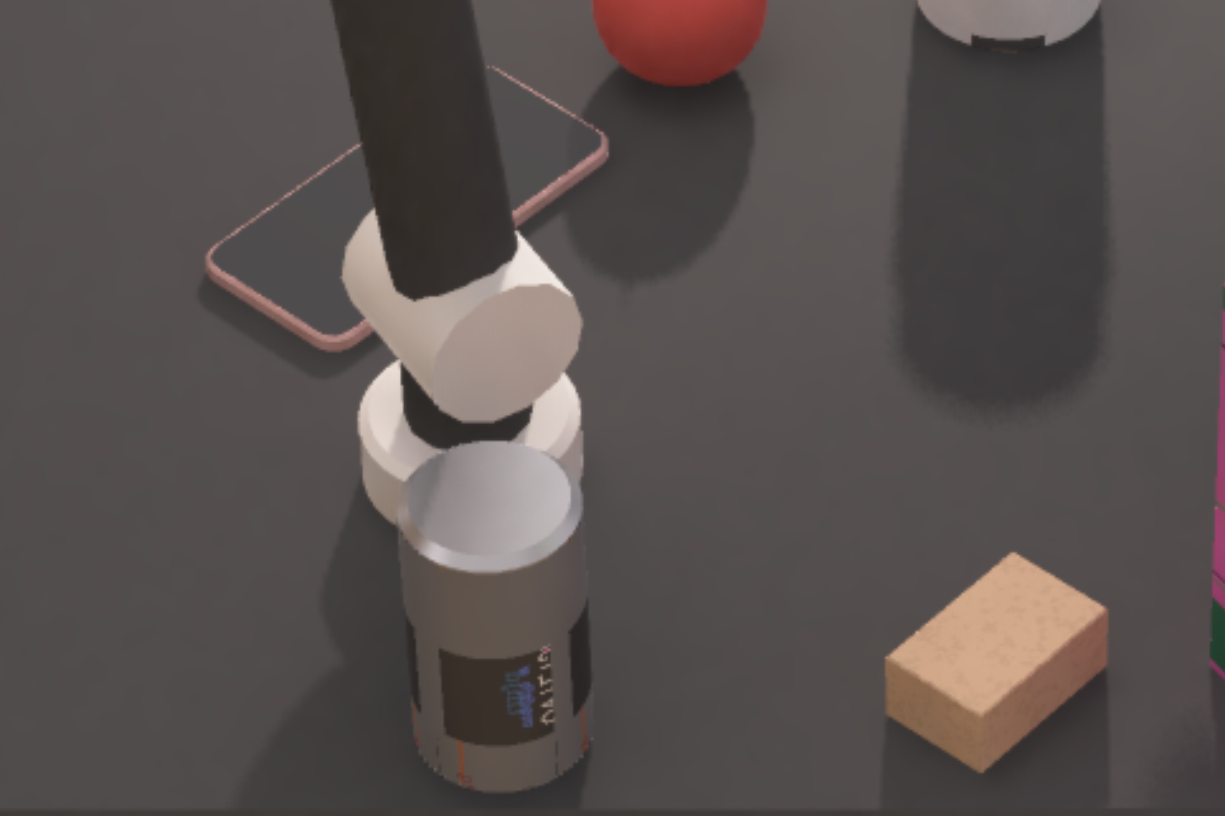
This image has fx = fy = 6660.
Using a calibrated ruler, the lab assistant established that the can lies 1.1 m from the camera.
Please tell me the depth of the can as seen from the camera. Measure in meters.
That's given as 1.1 m.
